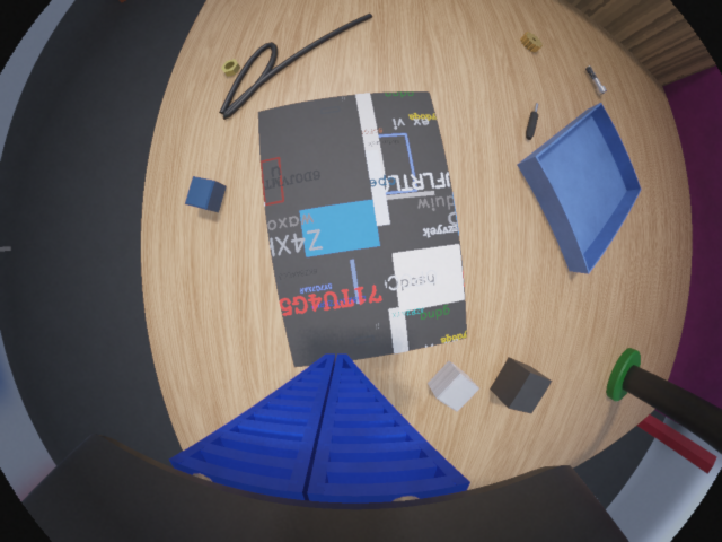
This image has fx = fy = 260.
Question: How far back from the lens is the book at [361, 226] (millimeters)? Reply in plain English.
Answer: The range from the camera to the book at [361, 226] is 162 mm.

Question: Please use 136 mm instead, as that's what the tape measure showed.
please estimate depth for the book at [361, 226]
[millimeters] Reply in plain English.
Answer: Seen from the camera, the book at [361, 226] lies at a depth of 136 mm.

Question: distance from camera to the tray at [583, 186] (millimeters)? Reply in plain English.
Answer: The scene depth at the tray at [583, 186] is 169 mm.

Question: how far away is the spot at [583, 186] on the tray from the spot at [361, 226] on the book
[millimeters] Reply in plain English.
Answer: In the real scene, the spot at [361, 226] on the book and the spot at [583, 186] on the tray are separated by 222 mm, point to point.

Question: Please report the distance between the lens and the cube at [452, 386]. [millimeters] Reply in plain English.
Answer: The range from the camera to the cube at [452, 386] is 155 mm.

